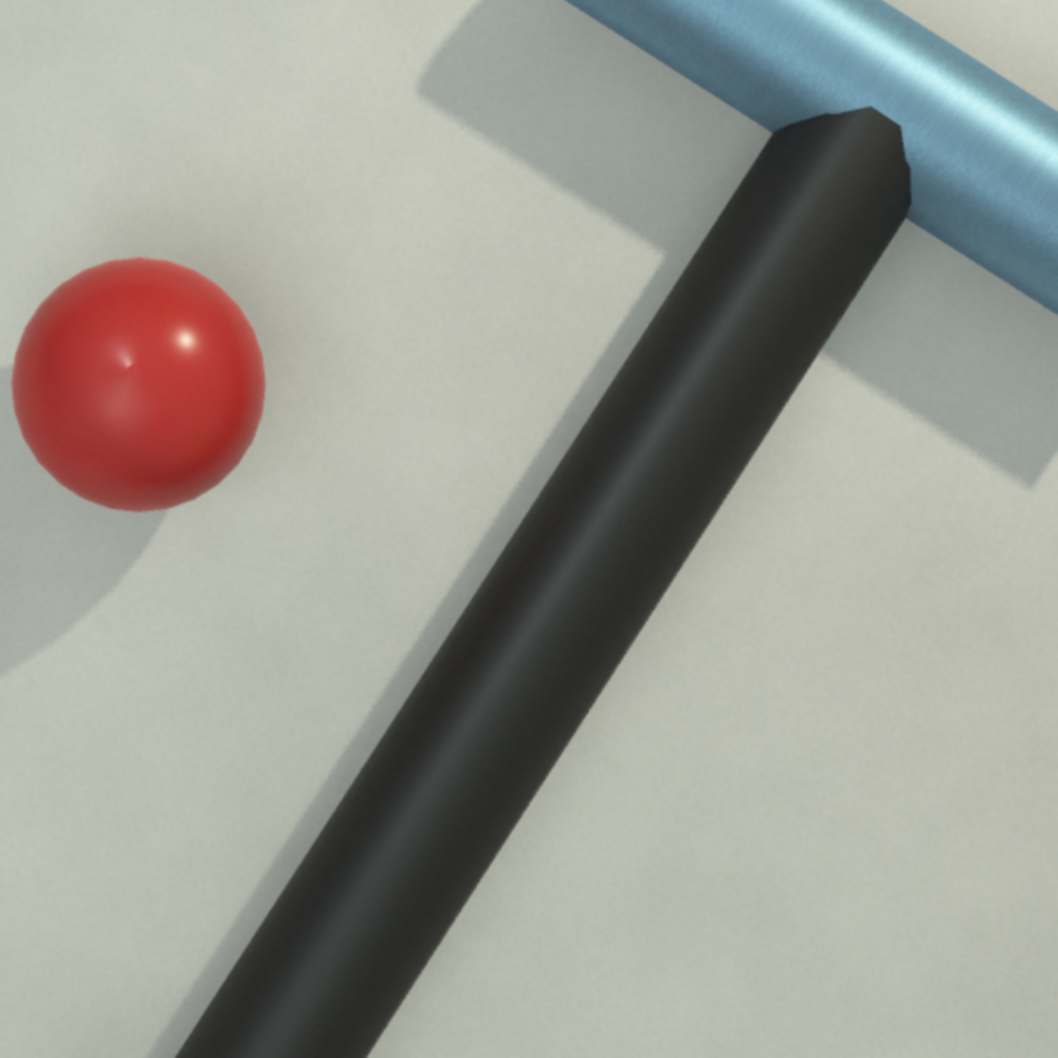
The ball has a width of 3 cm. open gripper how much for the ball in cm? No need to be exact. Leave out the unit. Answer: 3
